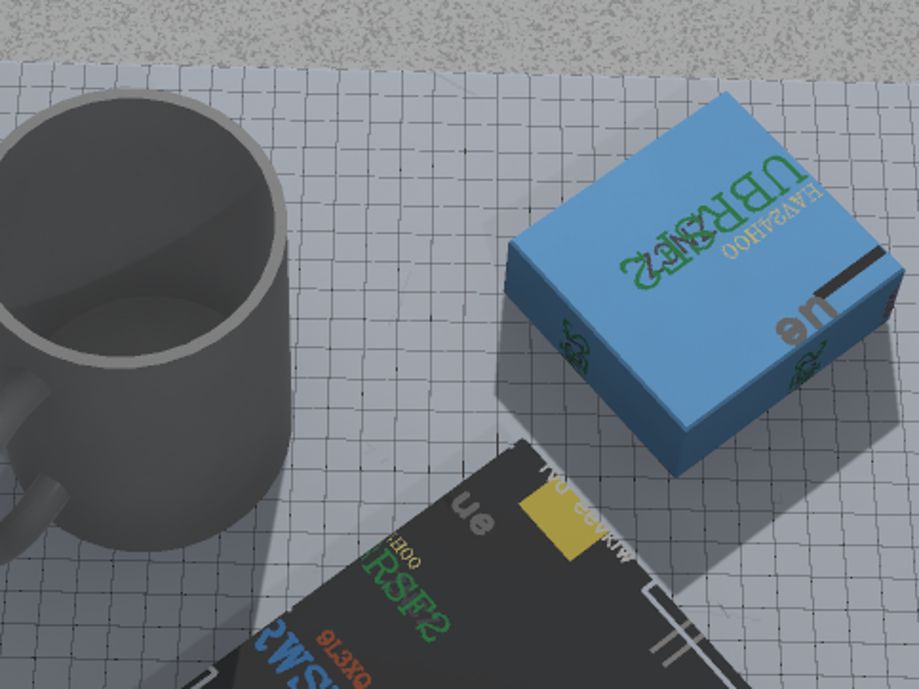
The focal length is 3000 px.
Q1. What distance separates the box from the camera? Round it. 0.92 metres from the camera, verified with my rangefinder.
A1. 0.92 metres.

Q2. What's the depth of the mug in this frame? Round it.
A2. Approximately 0.93 metres.

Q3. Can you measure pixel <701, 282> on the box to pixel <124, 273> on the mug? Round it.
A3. Approximately 0.18 metres.

